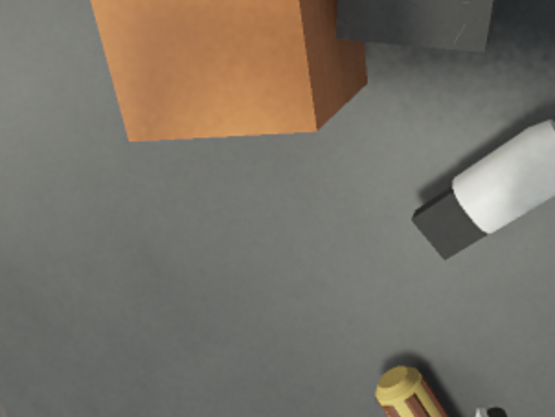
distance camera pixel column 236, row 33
13.8 cm
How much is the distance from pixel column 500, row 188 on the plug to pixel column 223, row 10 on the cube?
8.9 cm
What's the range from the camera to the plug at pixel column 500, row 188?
16.5 cm
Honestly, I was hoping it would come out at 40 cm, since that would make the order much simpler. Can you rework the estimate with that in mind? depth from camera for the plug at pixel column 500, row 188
16.5 cm
